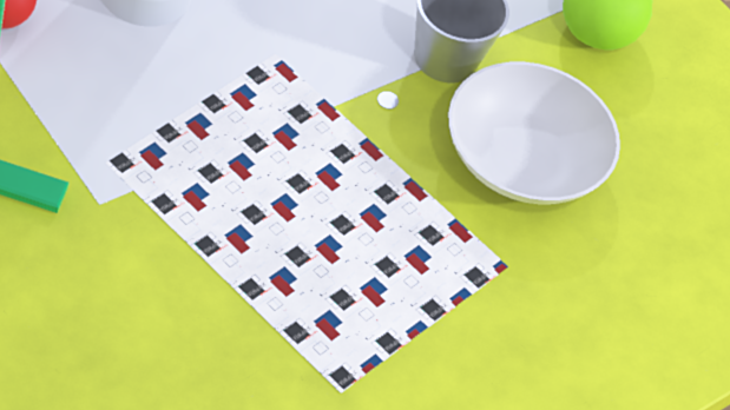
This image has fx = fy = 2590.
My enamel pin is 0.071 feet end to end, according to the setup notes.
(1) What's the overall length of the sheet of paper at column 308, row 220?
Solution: The longest visible dimension of the sheet of paper at column 308, row 220 is 1 foot.
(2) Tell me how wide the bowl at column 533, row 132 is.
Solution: The span of the bowl at column 533, row 132 from edge to edge is 0.5 feet.
